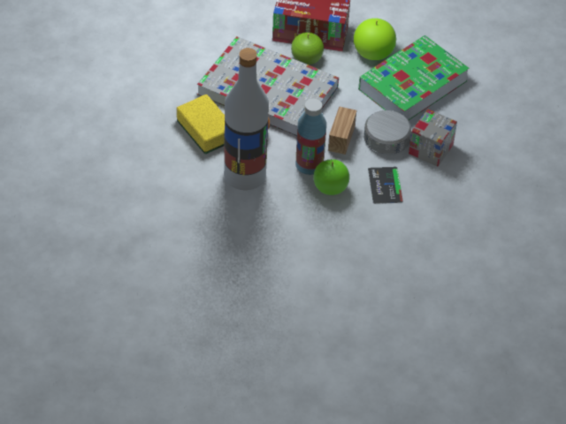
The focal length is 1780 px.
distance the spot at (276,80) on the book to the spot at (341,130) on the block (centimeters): 18
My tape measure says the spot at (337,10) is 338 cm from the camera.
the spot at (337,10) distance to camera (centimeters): 338
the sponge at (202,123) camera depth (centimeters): 323
